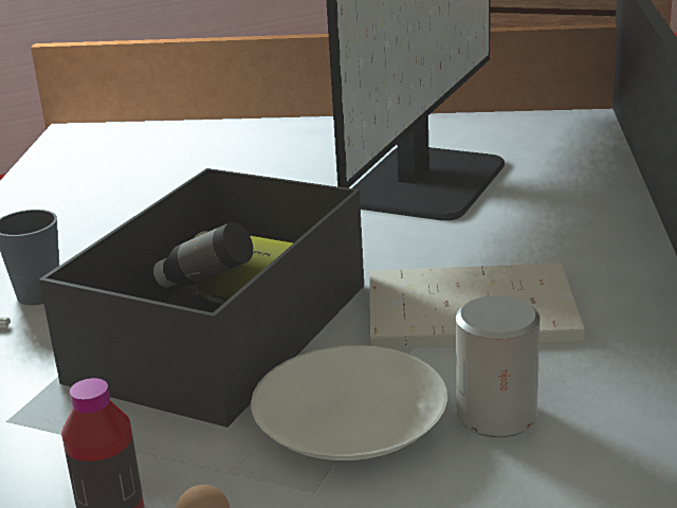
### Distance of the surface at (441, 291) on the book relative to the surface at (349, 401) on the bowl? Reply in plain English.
Just about 22 cm.

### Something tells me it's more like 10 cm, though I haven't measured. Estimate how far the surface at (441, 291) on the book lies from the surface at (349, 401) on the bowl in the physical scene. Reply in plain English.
It comes to 22 cm.

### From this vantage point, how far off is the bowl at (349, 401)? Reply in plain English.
Close to 106 cm.

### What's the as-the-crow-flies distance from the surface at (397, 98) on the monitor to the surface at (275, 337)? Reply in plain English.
I get 42 cm.

